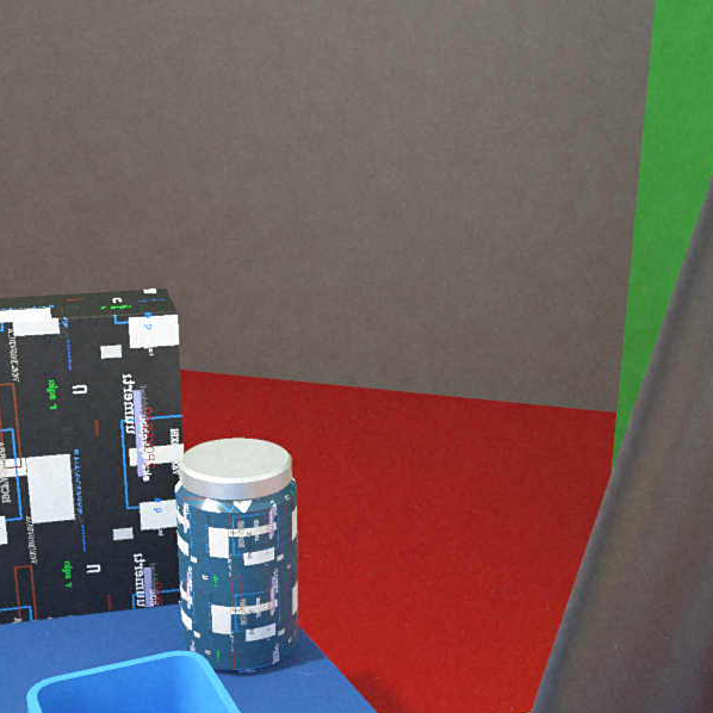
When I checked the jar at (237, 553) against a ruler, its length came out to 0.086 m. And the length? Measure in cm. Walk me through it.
Physical size ≈ 8.6 cm, as given
There's nothing to calculate: the length is 8.6 cm.
